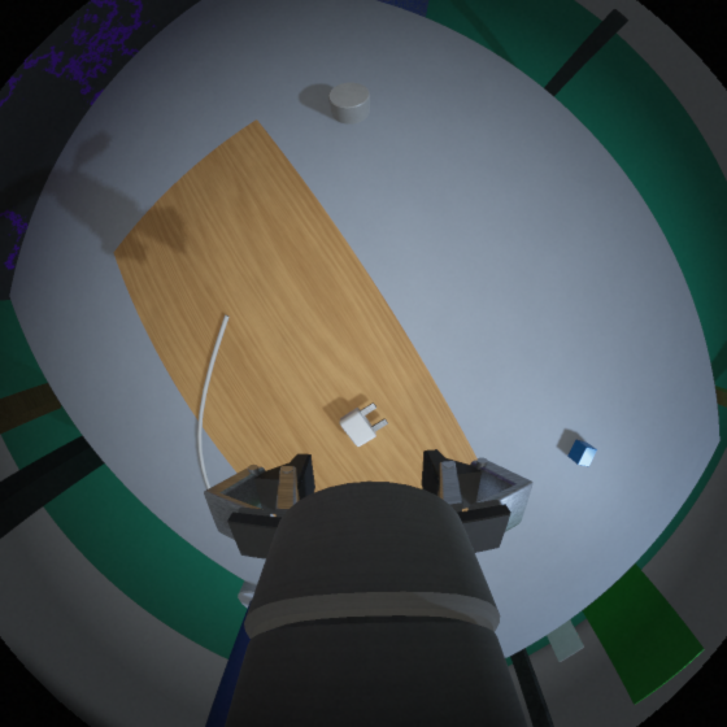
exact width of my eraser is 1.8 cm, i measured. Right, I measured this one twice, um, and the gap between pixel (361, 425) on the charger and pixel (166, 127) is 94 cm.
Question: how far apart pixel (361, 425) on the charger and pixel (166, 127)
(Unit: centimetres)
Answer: 94

